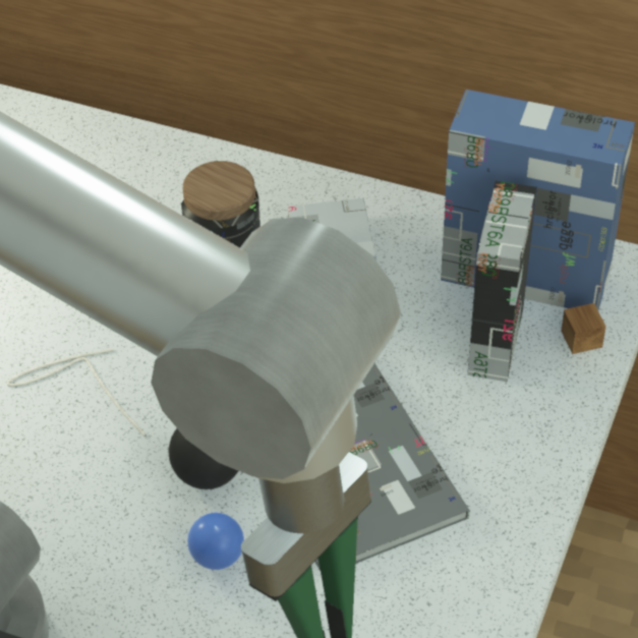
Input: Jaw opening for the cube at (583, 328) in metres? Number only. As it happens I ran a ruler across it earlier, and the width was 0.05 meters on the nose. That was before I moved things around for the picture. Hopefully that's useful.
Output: 0.05
